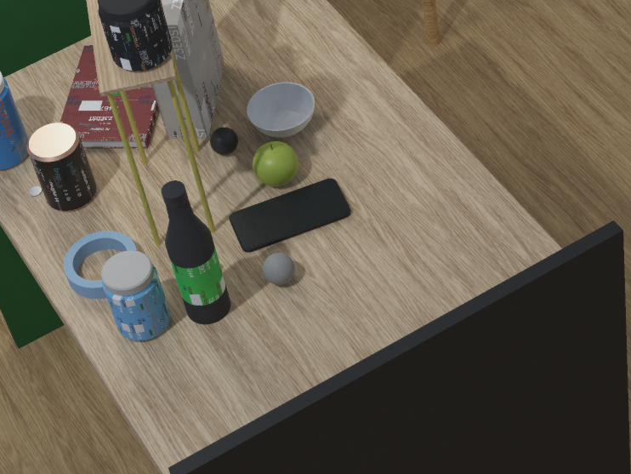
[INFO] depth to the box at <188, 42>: 8.3 feet
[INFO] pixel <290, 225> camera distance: 8.1 feet
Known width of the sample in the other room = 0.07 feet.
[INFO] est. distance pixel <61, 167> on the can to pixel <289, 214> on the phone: 1 foot
